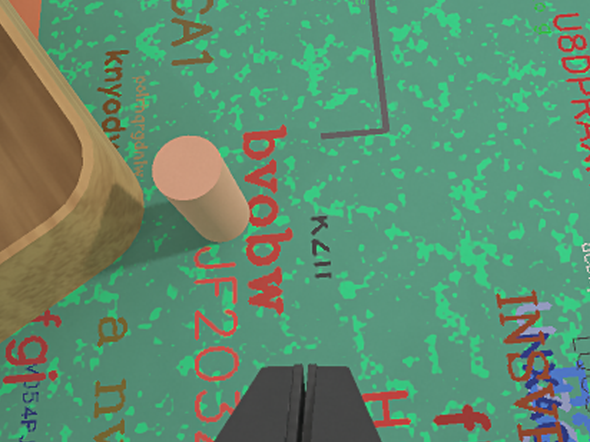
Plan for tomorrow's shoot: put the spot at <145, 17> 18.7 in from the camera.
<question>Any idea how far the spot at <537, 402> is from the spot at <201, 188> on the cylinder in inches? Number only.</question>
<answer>4.9</answer>
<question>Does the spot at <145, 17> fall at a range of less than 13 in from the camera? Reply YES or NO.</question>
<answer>YES.</answer>
